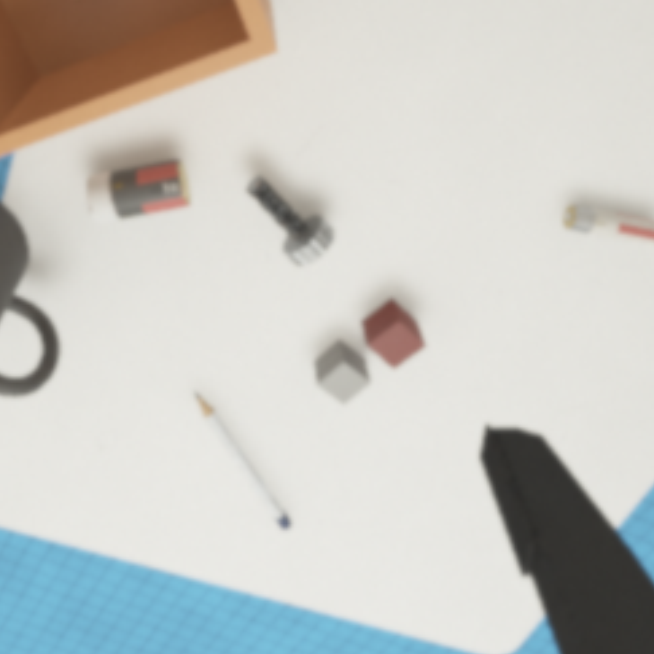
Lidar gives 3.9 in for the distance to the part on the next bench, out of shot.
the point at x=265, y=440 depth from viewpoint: 20 in
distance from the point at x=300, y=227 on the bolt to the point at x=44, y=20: 6.6 in
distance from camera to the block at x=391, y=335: 17.2 in
